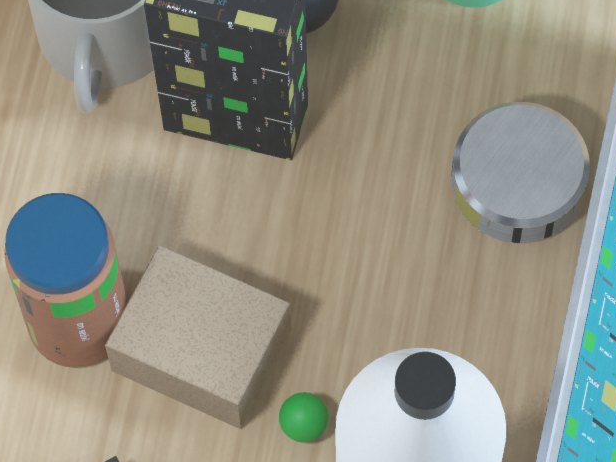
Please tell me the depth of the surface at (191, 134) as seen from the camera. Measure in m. 1.66
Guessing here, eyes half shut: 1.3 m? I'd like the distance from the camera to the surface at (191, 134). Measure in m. 1.66
